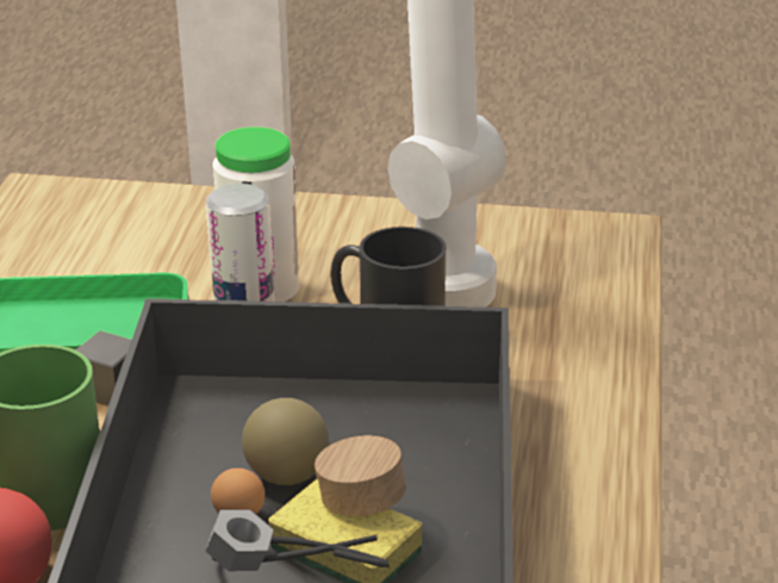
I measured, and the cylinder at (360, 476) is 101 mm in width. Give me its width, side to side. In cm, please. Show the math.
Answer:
Real span = 10.1 cm (from the question)
Answer: 10.1 cm
